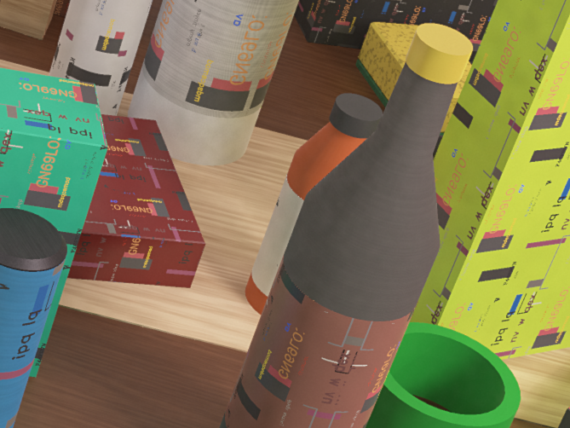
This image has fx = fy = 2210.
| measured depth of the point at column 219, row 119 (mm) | 1507 |
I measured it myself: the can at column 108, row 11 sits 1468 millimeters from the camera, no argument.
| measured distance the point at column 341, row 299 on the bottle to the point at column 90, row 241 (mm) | 254 |
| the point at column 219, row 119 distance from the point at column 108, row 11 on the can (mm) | 109 |
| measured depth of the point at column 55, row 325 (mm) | 1326 |
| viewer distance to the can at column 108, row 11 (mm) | 1468 |
